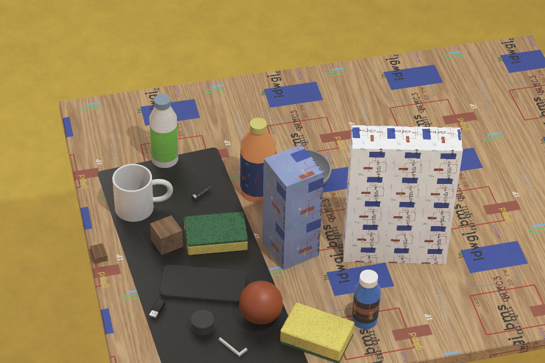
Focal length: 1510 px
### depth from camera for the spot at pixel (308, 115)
9.7 feet

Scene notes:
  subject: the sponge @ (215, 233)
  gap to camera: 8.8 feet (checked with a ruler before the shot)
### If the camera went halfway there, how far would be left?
4.4 feet

